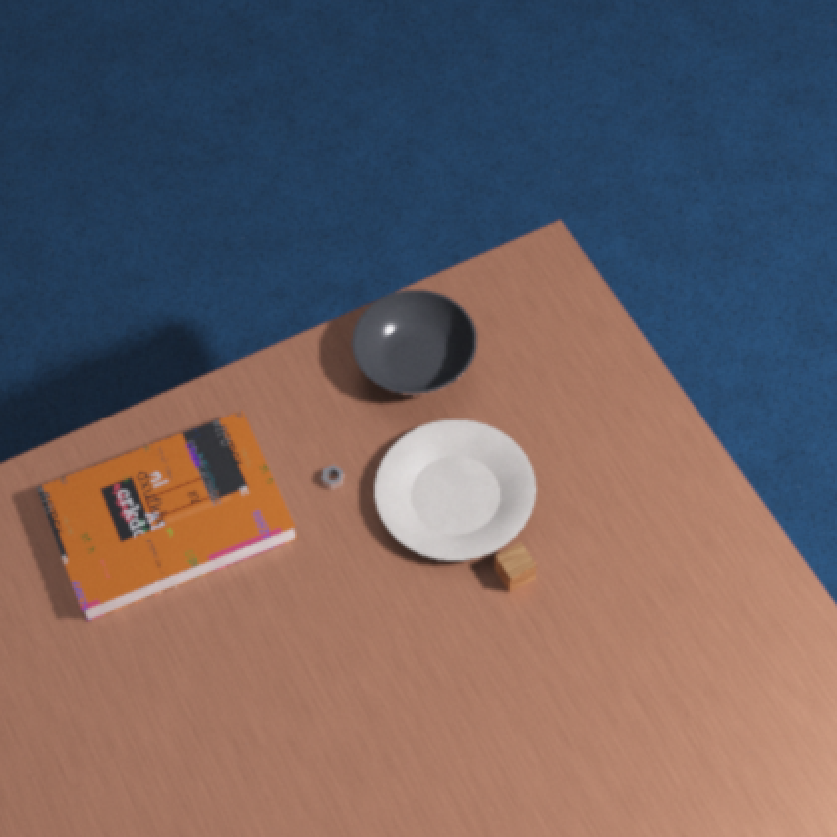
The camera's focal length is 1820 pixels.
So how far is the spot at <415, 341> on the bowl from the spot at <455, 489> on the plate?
0.18 metres
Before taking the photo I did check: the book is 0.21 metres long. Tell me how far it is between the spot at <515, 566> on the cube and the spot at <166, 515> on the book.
0.34 metres
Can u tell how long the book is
0.21 metres
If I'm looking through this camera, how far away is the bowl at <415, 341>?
1.87 metres
